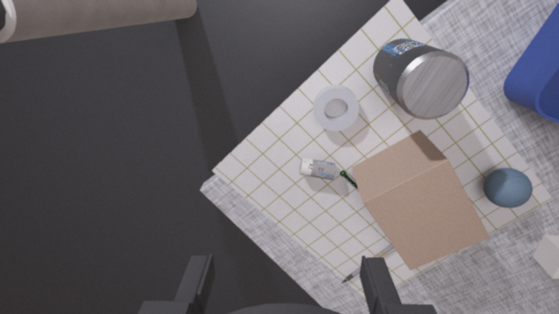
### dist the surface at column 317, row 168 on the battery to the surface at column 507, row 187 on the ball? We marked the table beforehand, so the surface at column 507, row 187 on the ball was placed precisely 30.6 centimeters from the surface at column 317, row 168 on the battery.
30.6 centimeters

